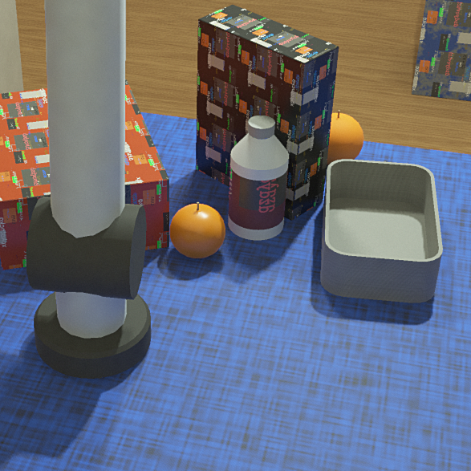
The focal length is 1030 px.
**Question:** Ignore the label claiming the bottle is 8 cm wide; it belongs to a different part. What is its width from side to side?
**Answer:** About 6.5 cm.

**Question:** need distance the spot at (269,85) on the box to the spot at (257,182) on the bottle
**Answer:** About 11.3 cm.

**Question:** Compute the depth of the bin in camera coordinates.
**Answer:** About 122.9 cm.

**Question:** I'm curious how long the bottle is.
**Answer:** About 14.8 cm.

